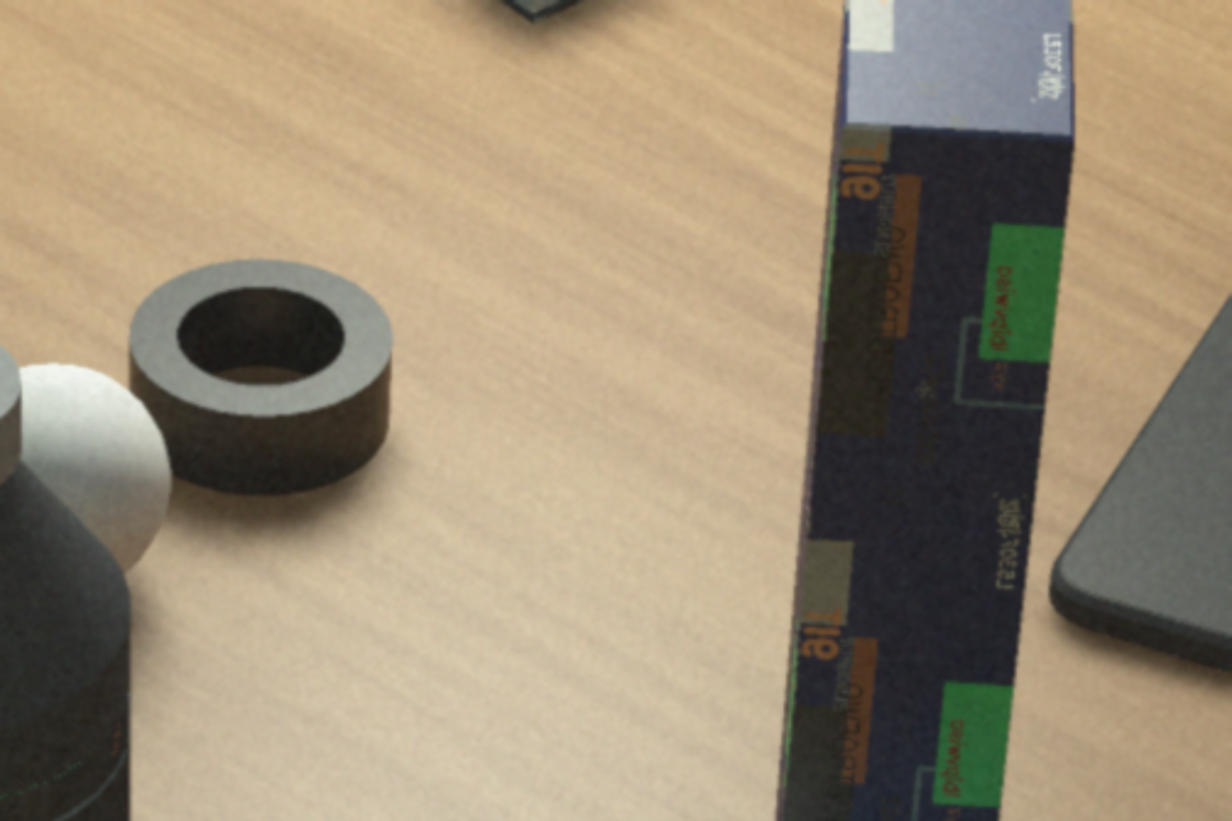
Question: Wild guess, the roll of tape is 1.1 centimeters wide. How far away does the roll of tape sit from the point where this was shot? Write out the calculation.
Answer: Actual size ≈ 4.9 cm
Edge pixels: (131, 378), (390, 378)
Size in the image = 390 - 131 = 259 px
Focal length ≈ 6890 px
Depth = focal length × actual size / size in the image = 6890 × 4.9 / 259 = 130.4 cm
